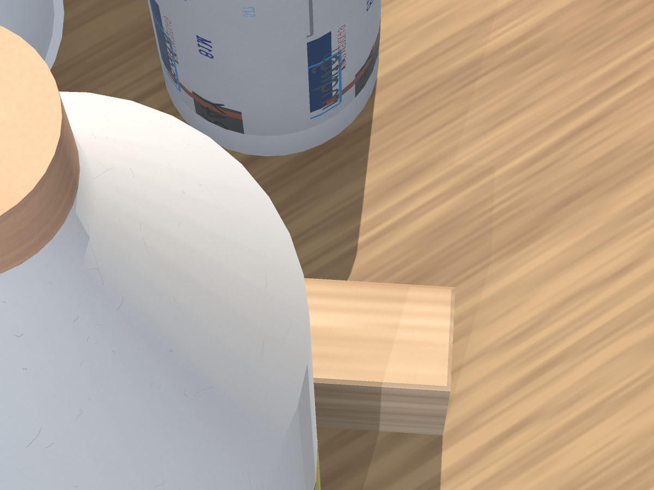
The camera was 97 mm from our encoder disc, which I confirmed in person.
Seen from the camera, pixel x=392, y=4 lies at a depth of 581 mm.
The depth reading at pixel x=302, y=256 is 549 mm.
